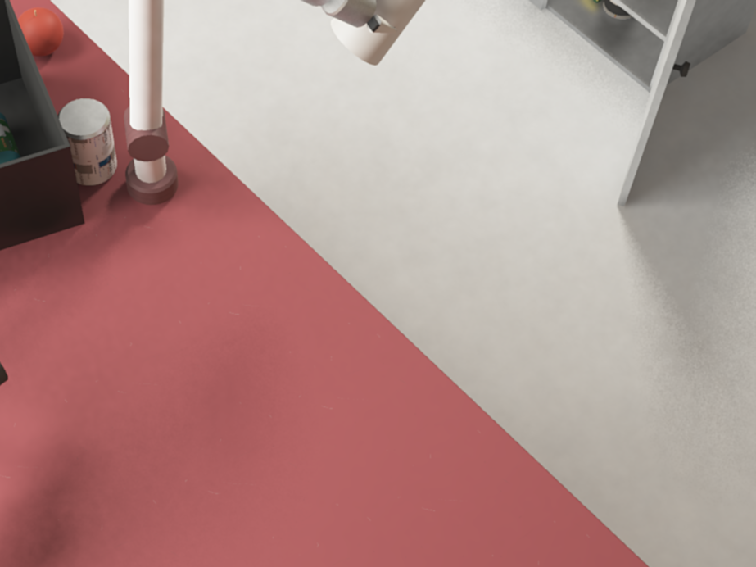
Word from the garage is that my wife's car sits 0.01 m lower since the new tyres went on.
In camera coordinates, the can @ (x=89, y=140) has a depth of 1.95 m.
